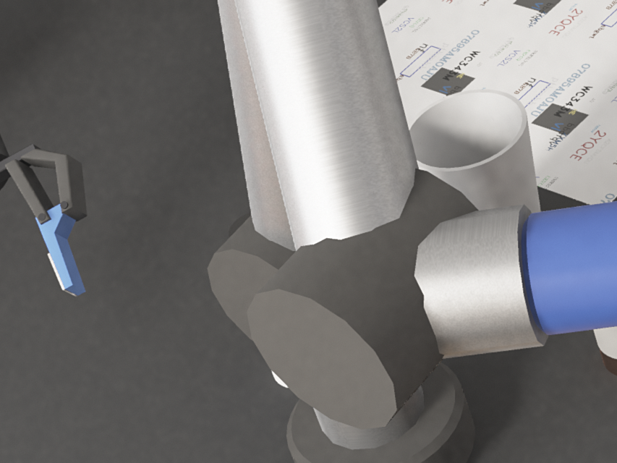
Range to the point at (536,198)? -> About 1.51 metres
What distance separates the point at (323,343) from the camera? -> About 1.062 metres
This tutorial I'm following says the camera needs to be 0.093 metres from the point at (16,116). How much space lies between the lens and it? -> About 1.828 metres
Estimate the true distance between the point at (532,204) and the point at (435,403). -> About 0.16 metres
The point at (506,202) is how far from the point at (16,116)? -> About 0.483 metres
